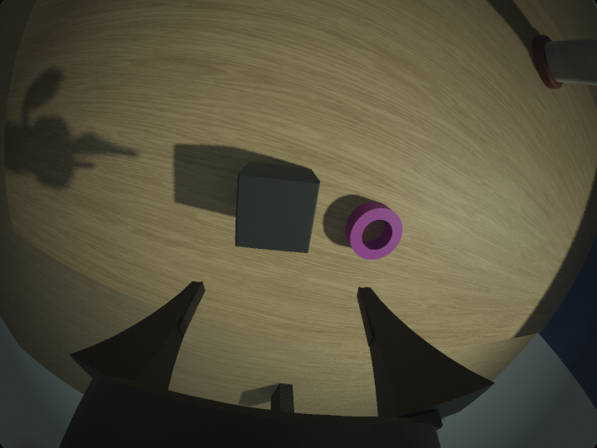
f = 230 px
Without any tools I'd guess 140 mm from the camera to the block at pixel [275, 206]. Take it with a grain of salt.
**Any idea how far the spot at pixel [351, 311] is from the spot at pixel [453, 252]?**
155 mm

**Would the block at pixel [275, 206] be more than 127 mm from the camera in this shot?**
Yes

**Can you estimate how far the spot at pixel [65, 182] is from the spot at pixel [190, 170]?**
190 mm

